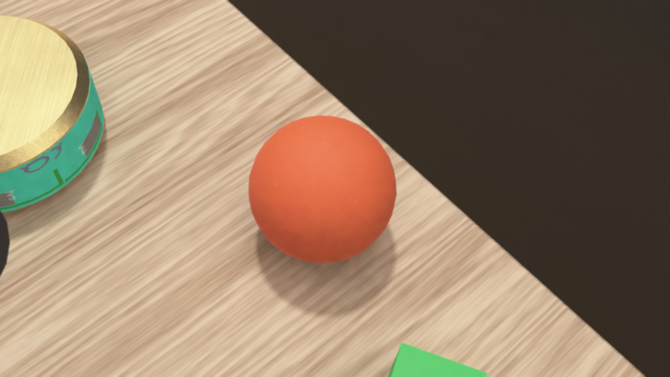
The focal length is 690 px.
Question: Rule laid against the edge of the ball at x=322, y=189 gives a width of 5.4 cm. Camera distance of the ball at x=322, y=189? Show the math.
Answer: Physical size ≈ 5.4 cm (from the question)
Opposite edges: (270, 241), (374, 137)
Size in the image = √((374 − 270)² + (241 − 137)²) = 147 px
Depth = focal length × physical size ÷ size in the image = 690 × 5.4 ÷ 147 = 25.3 cm
